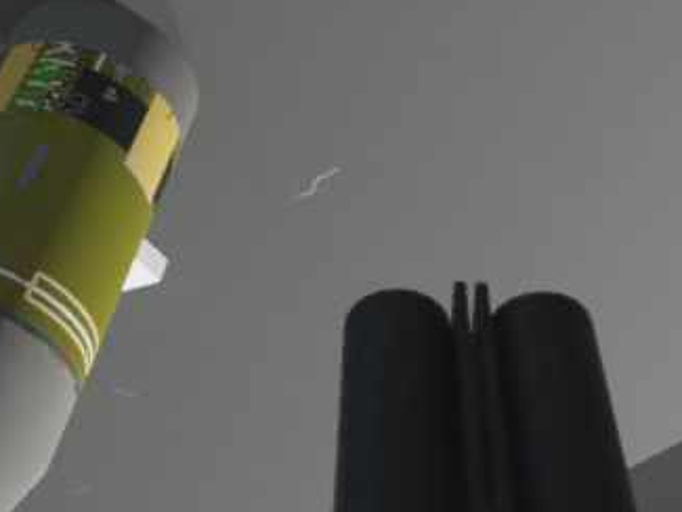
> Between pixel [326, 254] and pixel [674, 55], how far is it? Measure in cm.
11.2 cm
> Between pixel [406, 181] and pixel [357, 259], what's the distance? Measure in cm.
3.6 cm
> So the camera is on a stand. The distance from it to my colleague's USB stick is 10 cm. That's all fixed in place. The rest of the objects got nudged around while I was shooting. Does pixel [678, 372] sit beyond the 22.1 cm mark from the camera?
yes
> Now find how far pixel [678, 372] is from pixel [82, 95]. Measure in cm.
18.3 cm
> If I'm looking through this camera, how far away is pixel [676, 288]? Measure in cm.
26.8 cm
